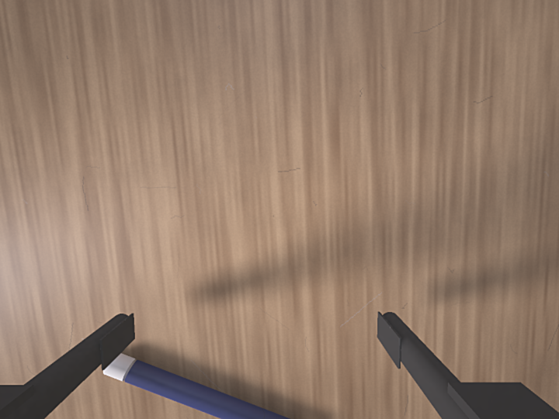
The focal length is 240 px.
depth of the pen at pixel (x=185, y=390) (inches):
4
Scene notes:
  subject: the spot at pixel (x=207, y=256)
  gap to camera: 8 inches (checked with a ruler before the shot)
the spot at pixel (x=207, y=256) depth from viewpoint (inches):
8
